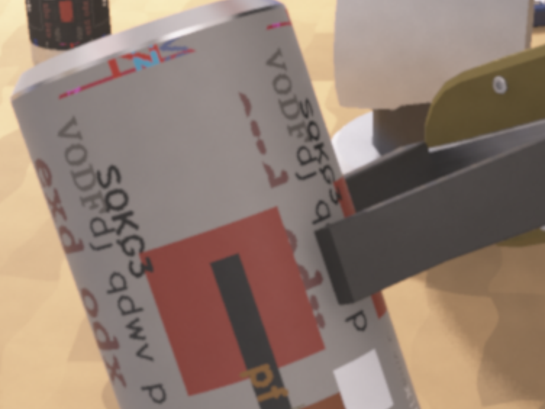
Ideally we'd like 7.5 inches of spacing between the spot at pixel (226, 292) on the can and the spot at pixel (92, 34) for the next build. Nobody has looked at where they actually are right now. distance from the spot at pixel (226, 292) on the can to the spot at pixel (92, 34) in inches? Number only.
26.6
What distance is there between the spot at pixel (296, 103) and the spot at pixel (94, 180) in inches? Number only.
1.8
